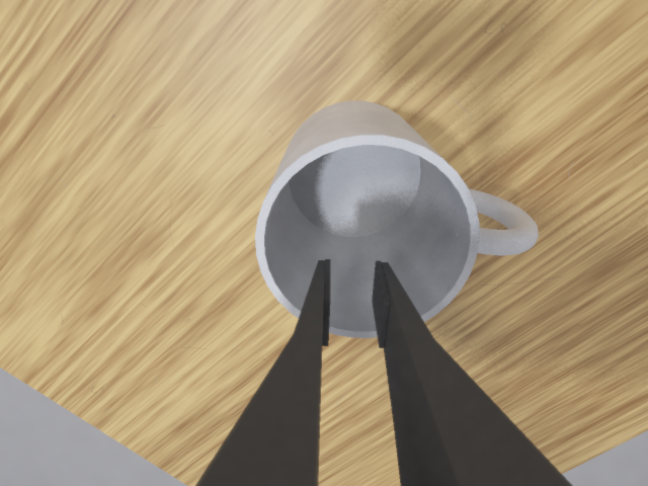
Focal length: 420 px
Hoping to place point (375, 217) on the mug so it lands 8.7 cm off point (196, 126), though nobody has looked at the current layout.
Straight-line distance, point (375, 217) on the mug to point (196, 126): 10.6 cm.
